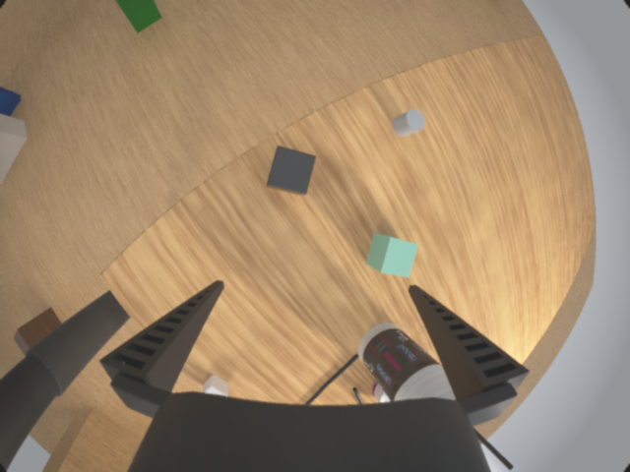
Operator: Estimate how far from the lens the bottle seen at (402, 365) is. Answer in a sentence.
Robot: The camera sees the bottle seen at (402, 365) at a depth of 19.3cm.
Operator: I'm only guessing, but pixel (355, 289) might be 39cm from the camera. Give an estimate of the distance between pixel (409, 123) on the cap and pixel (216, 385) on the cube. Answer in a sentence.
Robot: The vector from pixel (409, 123) on the cap to pixel (216, 385) on the cube has a length of 34.4cm.
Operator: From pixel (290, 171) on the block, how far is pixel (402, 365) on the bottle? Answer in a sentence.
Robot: Going straight from pixel (290, 171) on the block to pixel (402, 365) on the bottle covers 20cm.
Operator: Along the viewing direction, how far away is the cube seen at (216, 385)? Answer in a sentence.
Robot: Relative to the camera, the cube seen at (216, 385) sits at a depth of 21.6cm.
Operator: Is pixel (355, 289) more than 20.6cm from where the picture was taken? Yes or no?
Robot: yes
